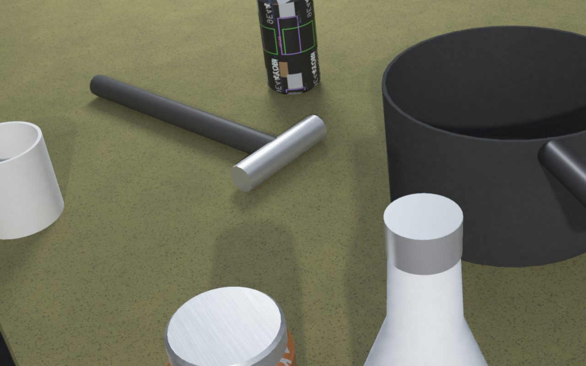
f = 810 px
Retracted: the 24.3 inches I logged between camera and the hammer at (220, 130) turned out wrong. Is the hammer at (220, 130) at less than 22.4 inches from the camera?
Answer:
no
